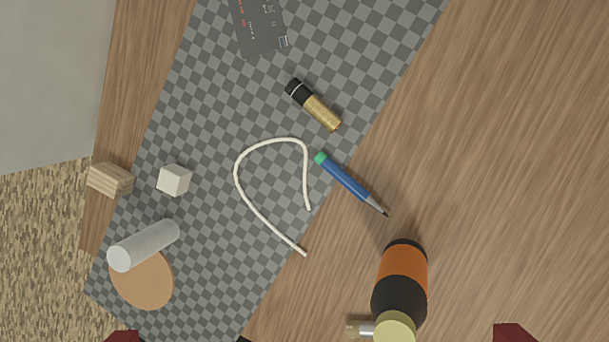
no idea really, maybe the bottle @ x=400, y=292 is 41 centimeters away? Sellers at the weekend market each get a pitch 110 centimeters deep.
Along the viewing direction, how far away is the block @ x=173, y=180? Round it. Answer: 43 centimeters.
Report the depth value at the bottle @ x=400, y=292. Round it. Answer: 30 centimeters.
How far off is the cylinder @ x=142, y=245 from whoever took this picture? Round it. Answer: 42 centimeters.
